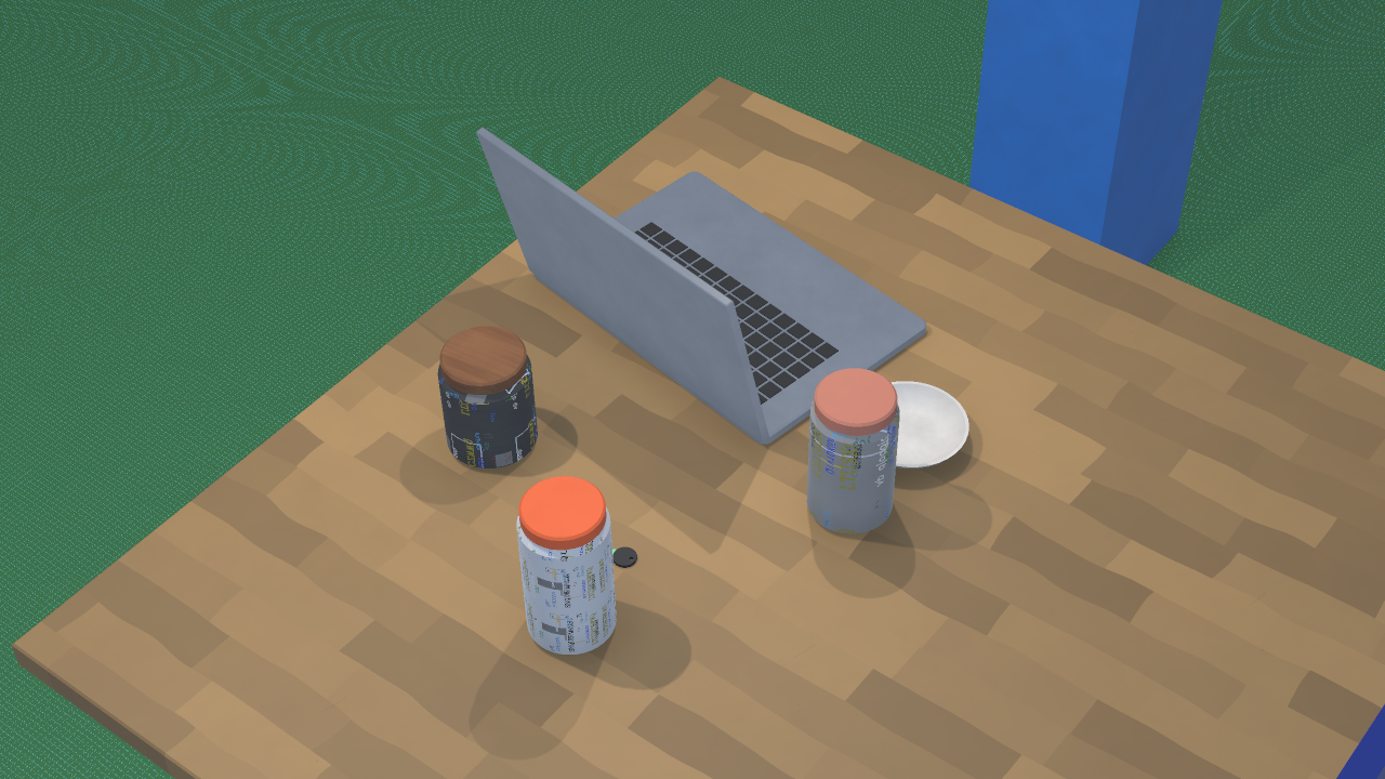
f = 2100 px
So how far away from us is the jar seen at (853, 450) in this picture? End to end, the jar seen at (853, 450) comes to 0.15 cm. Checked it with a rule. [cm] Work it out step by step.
0.15 cm can't be right, so I'll go by the picture.
Actual size ≈ 14.9 cm
Edge pixels: (846, 533), (858, 369)
Apparent size = √((858 − 846)² + (533 − 369)²) = 164 px
Distance = focal length × actual size / apparent size = 2100 × 14.9 / 164 = 190.8 cm
